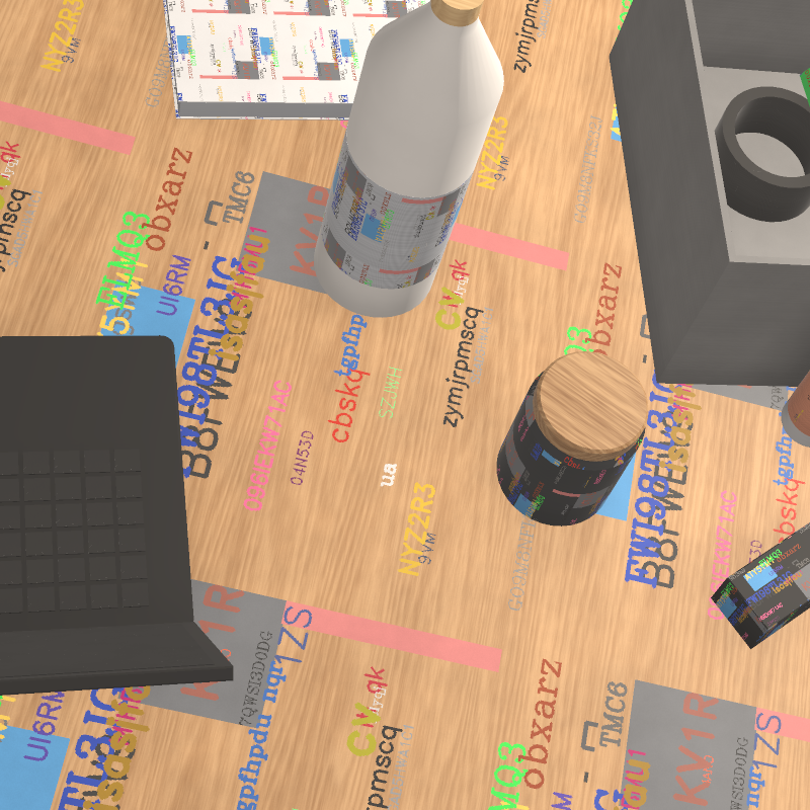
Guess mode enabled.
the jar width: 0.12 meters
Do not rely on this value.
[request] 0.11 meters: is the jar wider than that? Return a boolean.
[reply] false
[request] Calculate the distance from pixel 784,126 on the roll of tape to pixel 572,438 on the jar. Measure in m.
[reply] Around 0.42 meters, point to point.
